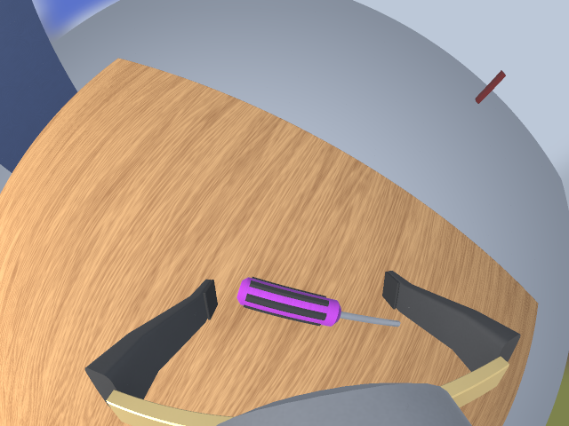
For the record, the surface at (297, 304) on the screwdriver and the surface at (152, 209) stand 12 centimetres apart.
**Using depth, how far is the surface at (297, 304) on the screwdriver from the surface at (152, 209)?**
12 centimetres

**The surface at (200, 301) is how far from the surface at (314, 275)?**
about 7.8 centimetres

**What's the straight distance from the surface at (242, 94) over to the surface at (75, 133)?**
about 132.6 centimetres

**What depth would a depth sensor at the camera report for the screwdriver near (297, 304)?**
about 12.5 centimetres

